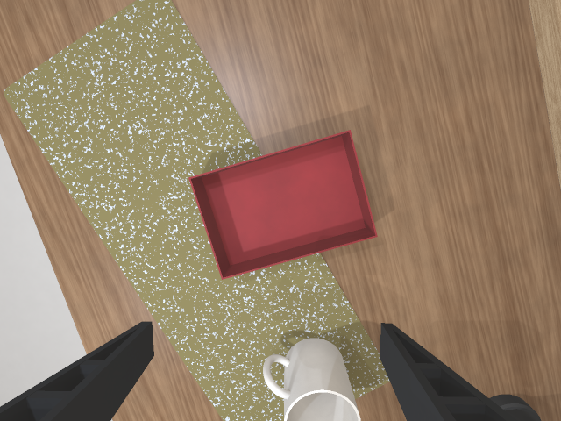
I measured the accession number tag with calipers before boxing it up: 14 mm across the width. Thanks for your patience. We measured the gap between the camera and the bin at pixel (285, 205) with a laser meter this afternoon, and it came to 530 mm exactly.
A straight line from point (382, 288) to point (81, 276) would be 526 mm long.
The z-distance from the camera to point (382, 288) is 553 mm.
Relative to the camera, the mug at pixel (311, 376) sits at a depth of 464 mm.
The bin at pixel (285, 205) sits 530 mm from the camera.
